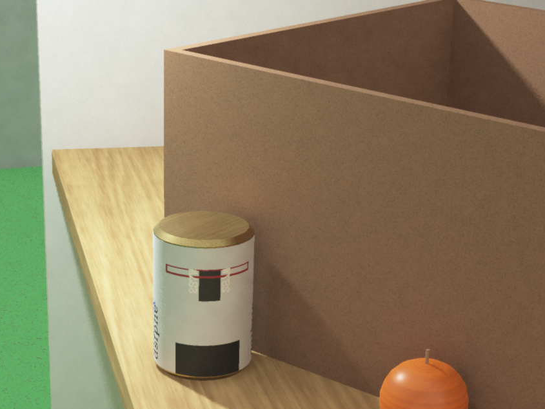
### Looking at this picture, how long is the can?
Approximately 13 cm.

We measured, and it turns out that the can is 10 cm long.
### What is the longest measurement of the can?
10 cm end to end.

